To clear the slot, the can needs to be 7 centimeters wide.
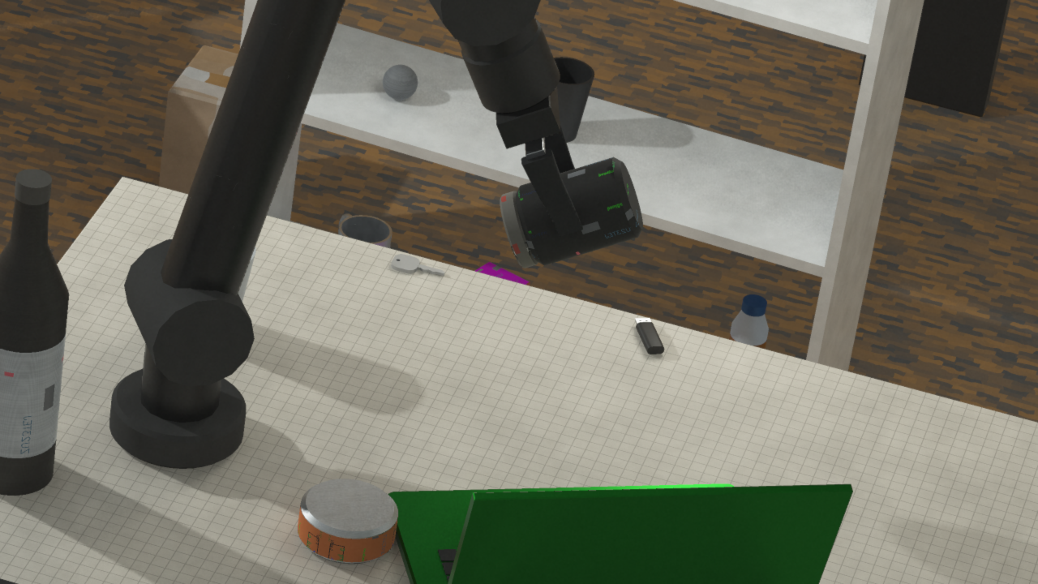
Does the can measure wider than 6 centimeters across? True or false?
true

